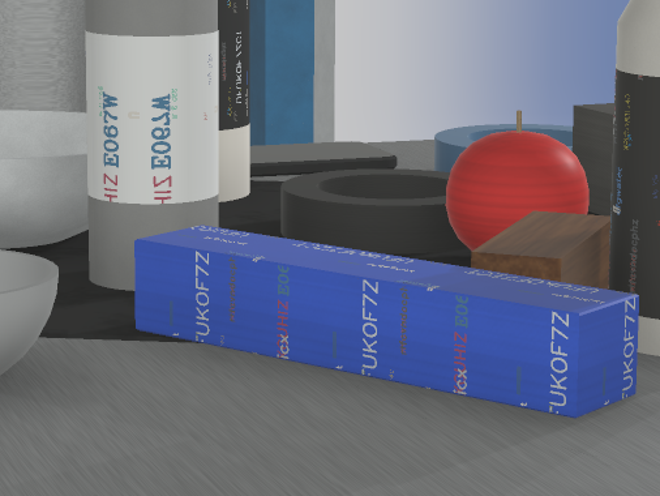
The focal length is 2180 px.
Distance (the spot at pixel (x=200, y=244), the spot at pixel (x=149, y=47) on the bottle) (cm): 11.5
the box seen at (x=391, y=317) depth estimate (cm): 82.7
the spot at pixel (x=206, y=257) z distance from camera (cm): 88.1
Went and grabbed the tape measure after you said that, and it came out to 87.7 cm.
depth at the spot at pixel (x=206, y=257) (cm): 87.7
